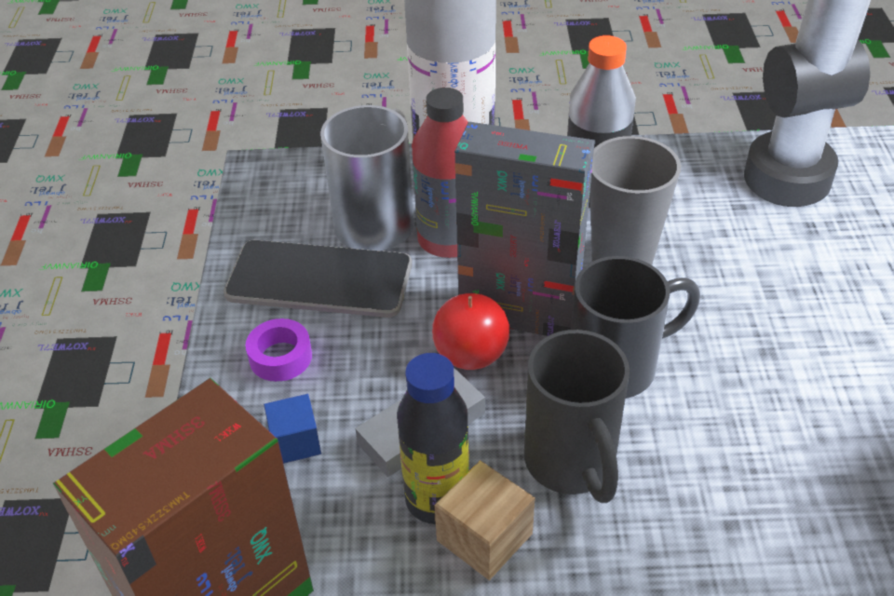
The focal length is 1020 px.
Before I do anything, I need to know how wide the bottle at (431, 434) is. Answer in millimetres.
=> Approximately 45 millimeters.
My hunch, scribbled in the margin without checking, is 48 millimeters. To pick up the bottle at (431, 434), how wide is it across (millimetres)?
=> Approximately 45 millimeters.
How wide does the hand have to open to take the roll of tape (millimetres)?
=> Approximately 49 millimeters.
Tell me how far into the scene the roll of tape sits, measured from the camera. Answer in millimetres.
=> Approximately 797 millimeters.
